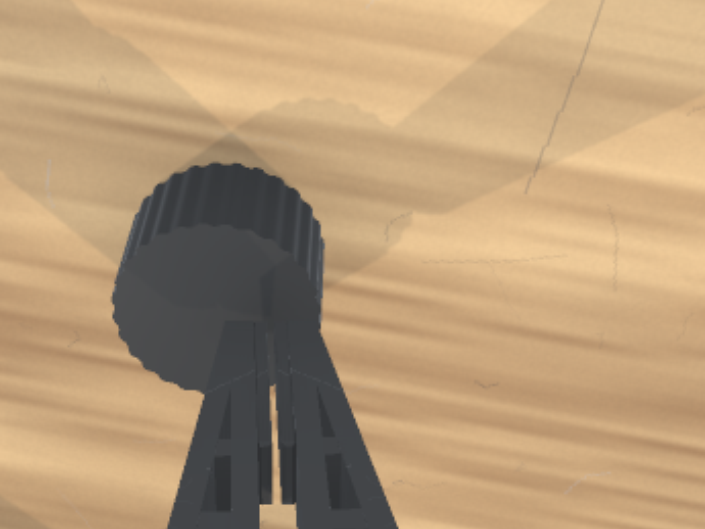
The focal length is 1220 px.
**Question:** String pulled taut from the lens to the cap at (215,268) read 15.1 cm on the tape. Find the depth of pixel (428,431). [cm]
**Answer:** 18.6

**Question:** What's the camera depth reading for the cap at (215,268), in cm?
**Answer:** 15.1

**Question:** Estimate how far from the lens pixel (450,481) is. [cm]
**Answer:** 19.1

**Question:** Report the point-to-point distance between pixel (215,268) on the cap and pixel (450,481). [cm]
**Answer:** 6.1

